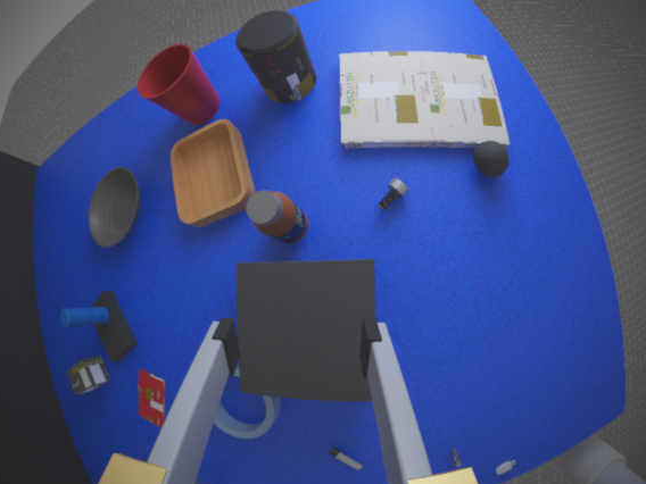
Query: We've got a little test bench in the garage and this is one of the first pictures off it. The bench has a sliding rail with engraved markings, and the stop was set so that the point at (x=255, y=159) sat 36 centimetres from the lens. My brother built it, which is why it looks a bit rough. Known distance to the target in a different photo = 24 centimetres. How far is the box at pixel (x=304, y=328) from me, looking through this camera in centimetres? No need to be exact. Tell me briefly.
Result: Depth: 24 centimetres.
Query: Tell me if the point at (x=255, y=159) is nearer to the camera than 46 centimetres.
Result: Yep
